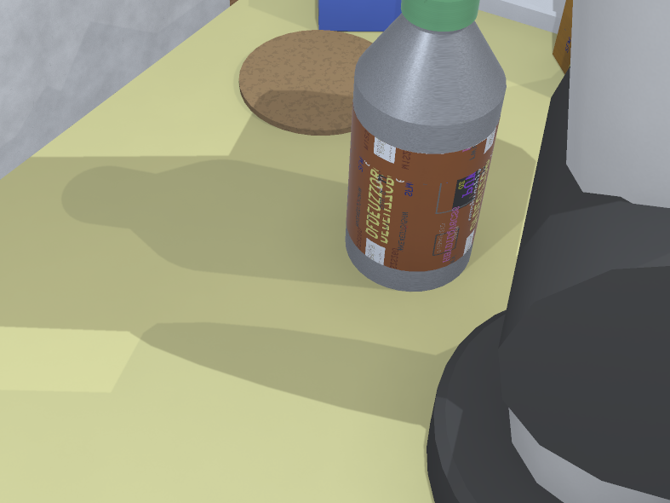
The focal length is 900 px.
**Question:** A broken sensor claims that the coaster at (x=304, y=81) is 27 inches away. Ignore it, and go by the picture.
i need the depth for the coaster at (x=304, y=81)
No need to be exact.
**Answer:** 21 inches

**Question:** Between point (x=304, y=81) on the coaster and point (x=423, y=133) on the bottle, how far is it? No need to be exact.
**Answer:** 7 inches

